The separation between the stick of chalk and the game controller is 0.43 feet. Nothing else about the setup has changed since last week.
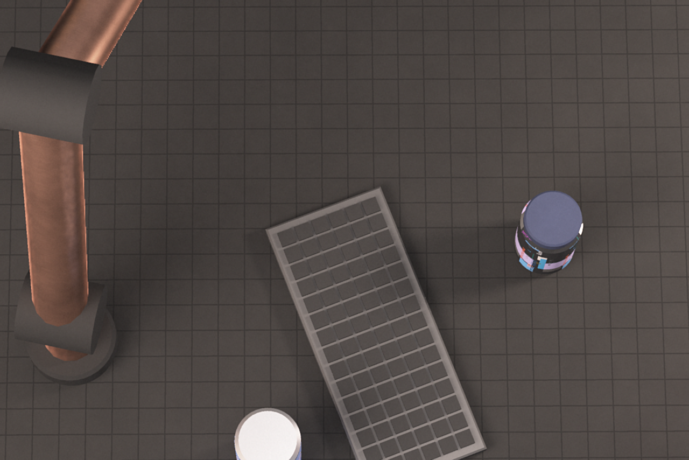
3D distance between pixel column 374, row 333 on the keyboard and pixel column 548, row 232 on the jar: 0.7 feet
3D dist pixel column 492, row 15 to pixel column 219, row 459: 1.9 feet
